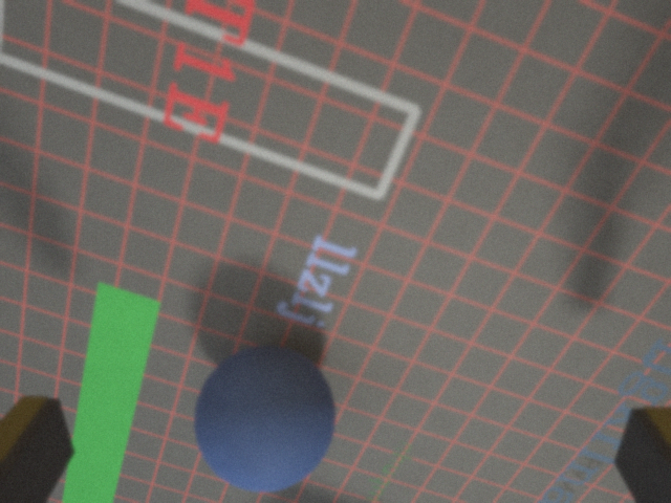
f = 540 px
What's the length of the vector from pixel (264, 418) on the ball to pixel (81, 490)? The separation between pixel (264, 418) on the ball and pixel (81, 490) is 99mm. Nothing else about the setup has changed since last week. 99mm
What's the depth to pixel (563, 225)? 117mm
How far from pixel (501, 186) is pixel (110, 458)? 138mm
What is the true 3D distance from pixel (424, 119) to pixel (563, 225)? 39mm
